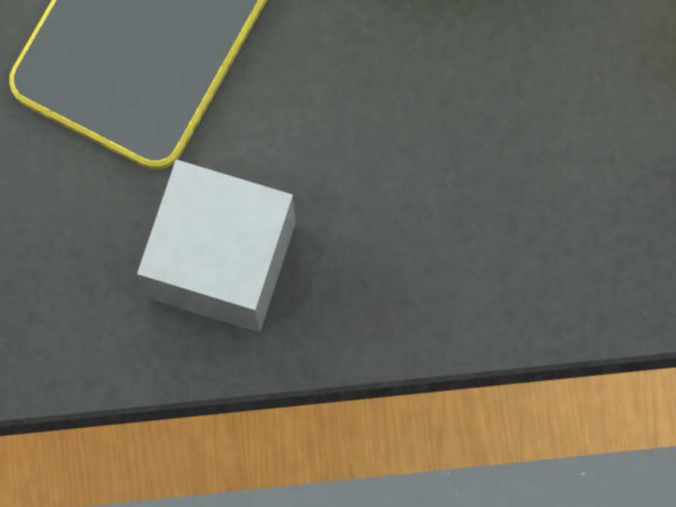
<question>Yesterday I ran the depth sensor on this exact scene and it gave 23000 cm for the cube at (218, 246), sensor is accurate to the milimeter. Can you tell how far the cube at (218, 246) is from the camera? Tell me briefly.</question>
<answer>About 82.4 cm, going by the photo. Is 23000 cm a typo?</answer>
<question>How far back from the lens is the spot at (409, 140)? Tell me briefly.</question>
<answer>88.2 cm.</answer>
